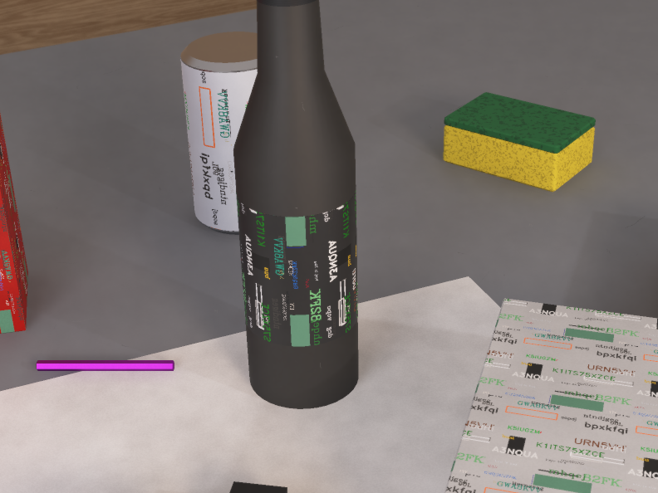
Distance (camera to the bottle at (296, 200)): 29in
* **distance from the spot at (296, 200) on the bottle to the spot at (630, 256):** 14.7in
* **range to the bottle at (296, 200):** 29in
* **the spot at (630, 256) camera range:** 38.9in
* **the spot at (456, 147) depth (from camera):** 44.8in
